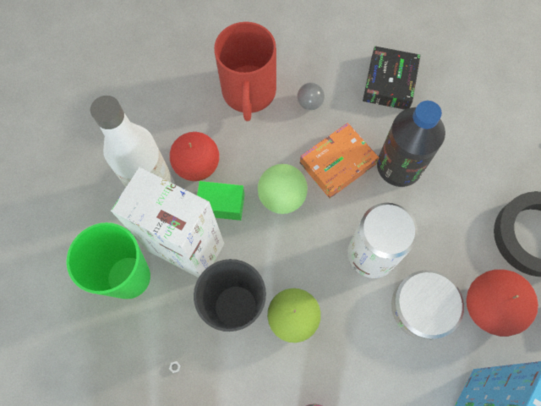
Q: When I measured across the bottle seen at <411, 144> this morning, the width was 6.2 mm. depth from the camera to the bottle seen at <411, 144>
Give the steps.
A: 6.2 mm can't be right, so I'll go by the picture.
True size ≈ 6.2 cm
Edges: (391, 128), (433, 157)
Size in pixels = √((433 − 391)² + (157 − 128)²) = 51 px
Focal length ≈ 550 px
Distance = focal length × true size / size in pixels = 550 × 6.2 / 51 = 66.9 cm
